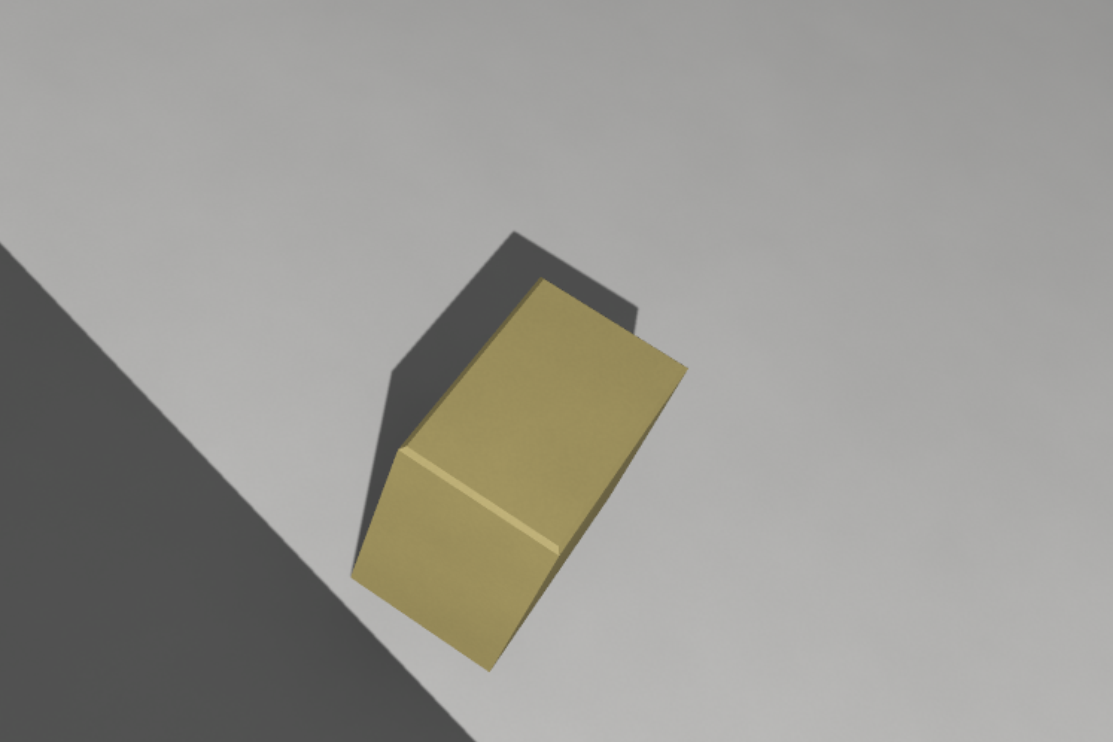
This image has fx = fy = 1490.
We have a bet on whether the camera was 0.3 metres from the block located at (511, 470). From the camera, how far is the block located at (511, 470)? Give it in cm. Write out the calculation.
Real size ≈ 3.7 cm
Opposite edges: (429, 411), (591, 522)
Size in the image = sqrt((591 - 429)^2 + (522 - 411)^2) = 196 px
Depth = focal length * real size / size in the image = 1490 * 3.7 / 196 = 28.1 cm
